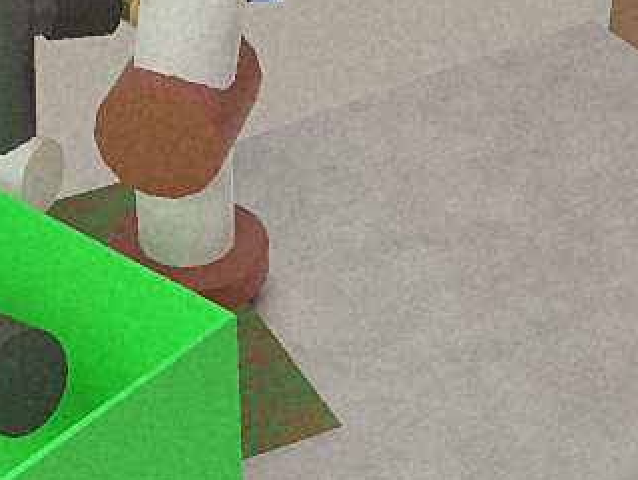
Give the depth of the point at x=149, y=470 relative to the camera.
47.3 inches
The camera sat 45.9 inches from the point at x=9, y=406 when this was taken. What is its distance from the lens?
45.9 inches
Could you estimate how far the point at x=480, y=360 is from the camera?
56.7 inches
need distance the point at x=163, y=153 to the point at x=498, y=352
12.5 inches
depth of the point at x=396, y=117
68.3 inches
